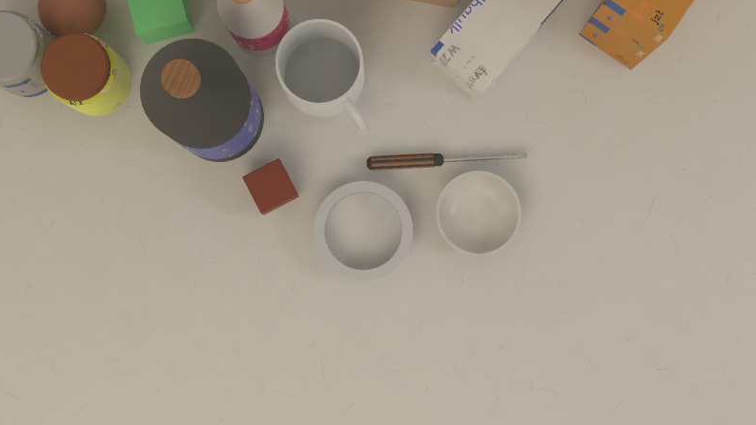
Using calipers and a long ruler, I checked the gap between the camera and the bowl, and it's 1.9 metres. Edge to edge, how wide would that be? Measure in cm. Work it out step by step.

Distance ≈ 190.0 cm (your figure)
Edge pixels: (436, 213), (521, 213)
Apparent size = 521 − 436 = 85 px
Focal length ≈ 1560 px
True size = distance × apparent size / focal length = 190.0 × 85 / 1560 = 10.4 cm
